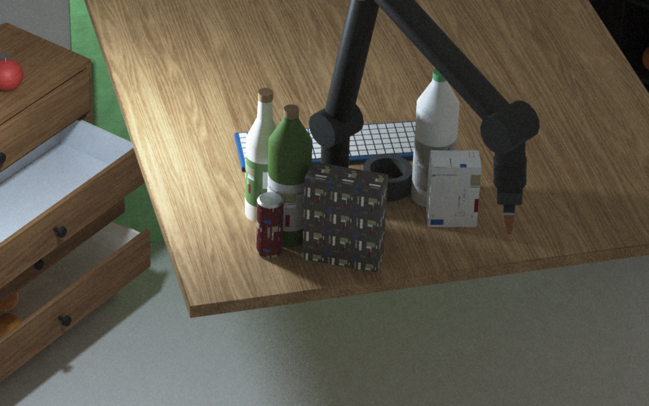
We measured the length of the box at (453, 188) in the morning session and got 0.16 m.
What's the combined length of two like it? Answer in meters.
0.32 m.
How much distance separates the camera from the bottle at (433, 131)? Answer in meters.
4.82 m.
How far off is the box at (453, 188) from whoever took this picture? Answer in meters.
4.82 m.
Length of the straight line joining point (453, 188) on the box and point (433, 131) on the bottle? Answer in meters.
0.12 m.
